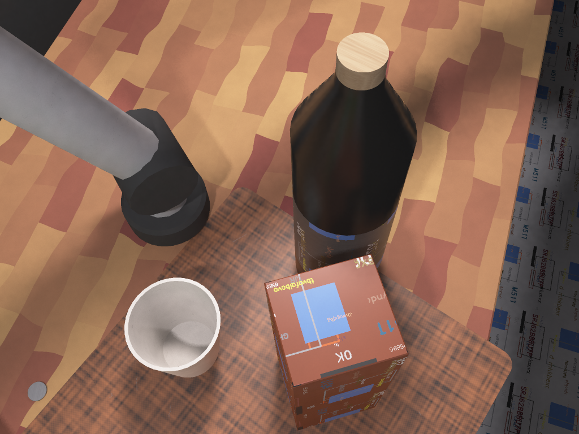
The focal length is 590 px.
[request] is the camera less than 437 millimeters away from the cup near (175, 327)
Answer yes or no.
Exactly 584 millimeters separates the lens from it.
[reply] no
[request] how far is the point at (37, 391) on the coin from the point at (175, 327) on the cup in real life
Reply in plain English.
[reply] 140 millimeters
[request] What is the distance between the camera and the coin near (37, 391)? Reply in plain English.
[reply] It's 562 millimeters away.
